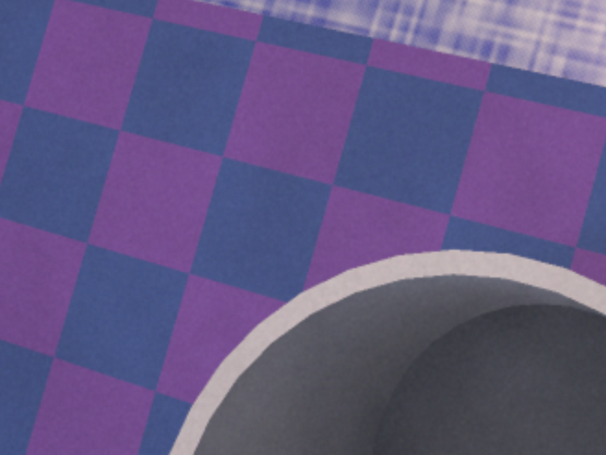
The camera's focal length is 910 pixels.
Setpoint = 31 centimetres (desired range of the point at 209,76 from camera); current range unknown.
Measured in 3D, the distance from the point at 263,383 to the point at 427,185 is 9 centimetres.
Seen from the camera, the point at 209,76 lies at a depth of 23 centimetres.
